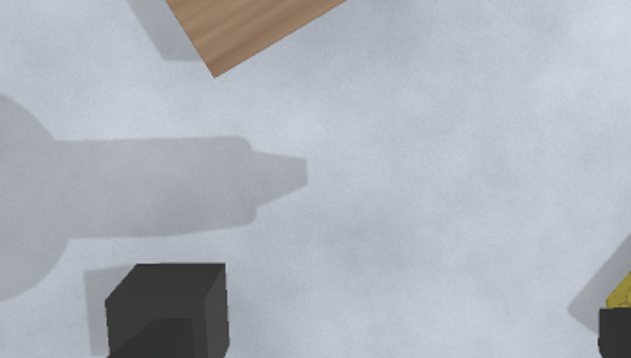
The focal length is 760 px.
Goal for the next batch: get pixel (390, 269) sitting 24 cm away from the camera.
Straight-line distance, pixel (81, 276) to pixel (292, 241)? 8 cm.
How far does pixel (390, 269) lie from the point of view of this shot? 28.3 cm.
